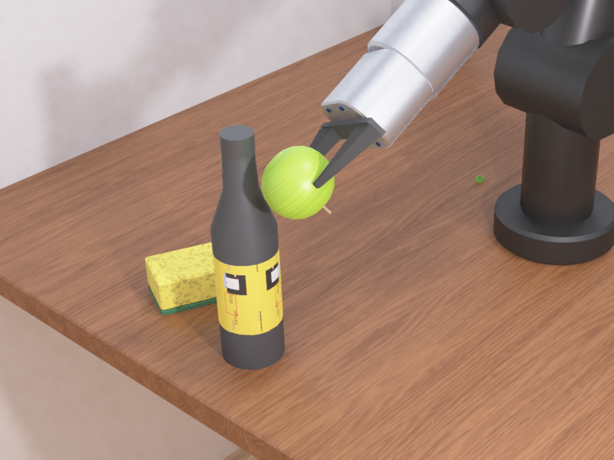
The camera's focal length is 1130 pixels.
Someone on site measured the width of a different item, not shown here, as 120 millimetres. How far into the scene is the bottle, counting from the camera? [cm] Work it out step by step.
True size ≈ 5.8 cm
Opposite edges: (212, 249), (278, 244)
Apparent size = √((278 - 212)² + (249 - 244)²) = 66 px
Depth = focal length · true size / apparent size = 1130 · 5.8 / 66 = 99.3 cm
